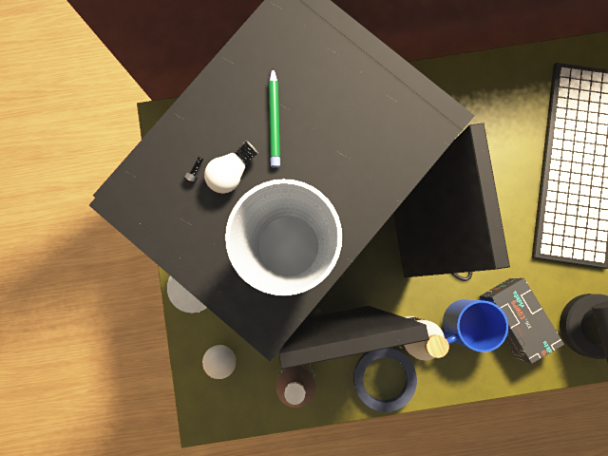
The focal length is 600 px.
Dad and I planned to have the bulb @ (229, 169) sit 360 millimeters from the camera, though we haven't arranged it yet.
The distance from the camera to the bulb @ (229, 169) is 517 millimeters.
